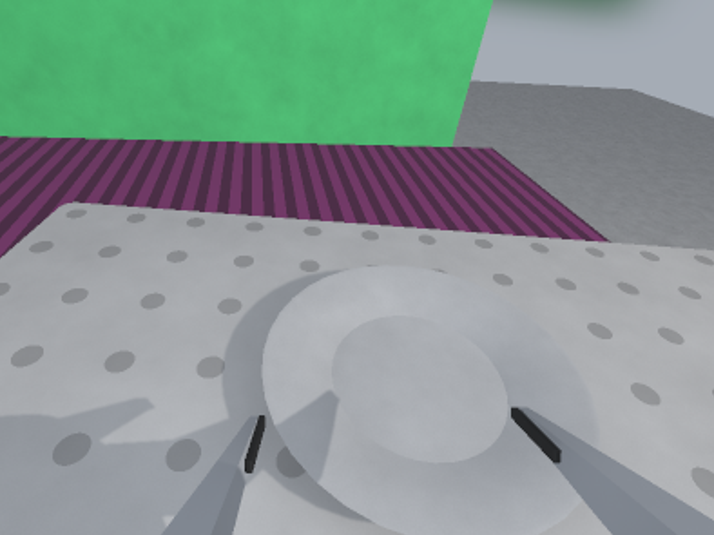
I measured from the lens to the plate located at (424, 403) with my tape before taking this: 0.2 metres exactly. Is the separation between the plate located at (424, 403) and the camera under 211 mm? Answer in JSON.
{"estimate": true}

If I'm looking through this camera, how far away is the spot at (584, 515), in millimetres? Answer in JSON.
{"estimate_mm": 170}

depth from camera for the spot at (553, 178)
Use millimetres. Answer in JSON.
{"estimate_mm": 2447}

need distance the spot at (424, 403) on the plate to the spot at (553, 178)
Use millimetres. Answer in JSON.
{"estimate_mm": 2585}

